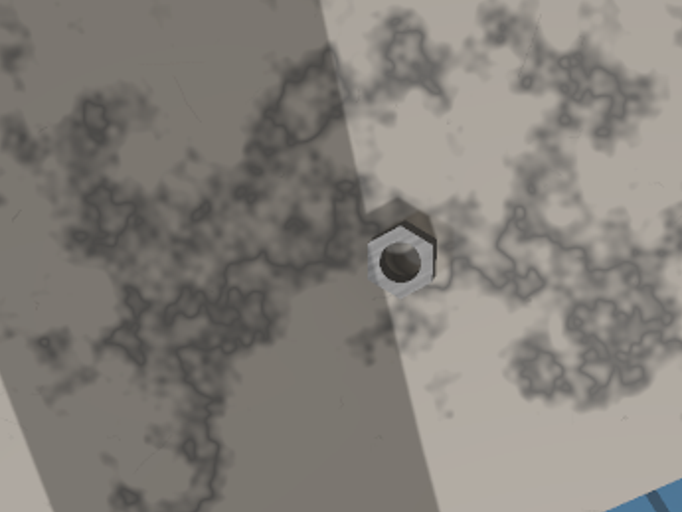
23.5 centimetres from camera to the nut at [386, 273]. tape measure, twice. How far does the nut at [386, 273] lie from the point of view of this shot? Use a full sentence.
The nut at [386, 273] is at a depth of 23.5 centimetres.
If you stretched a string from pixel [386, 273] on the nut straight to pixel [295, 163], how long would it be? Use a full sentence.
A straight line from pixel [386, 273] on the nut to pixel [295, 163] would be 2.6 centimetres long.
